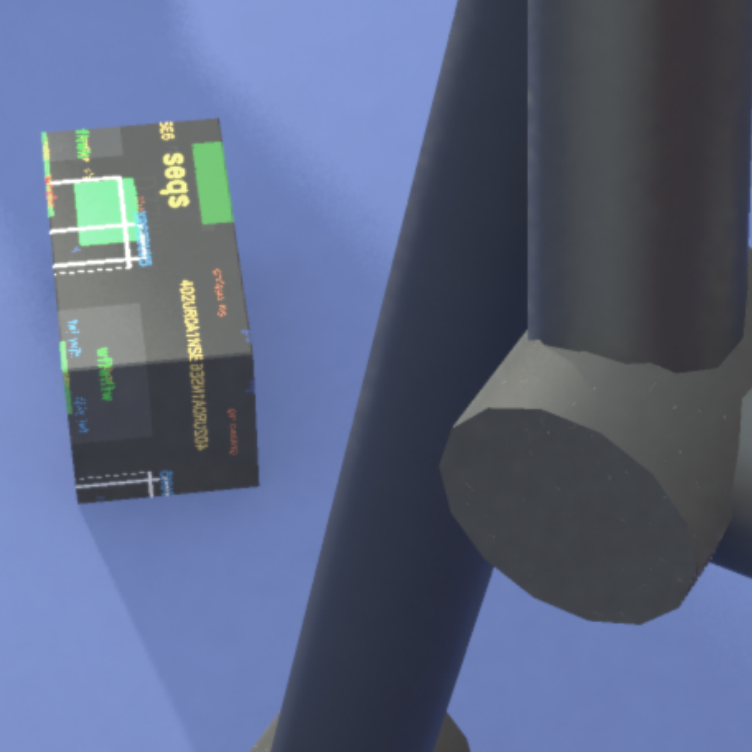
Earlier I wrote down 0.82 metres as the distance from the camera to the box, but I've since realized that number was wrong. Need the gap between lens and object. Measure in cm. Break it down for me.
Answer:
Physical size ≈ 7.0 cm
Edge pixels: (57, 318), (244, 301)
Apparent size = √((244 - 57)² + (318 - 301)²) = 188 px
Focal length ≈ 3090 px
Depth = focal length × physical size / apparent size = 3090 × 7.0 / 188 = 115.1 cm
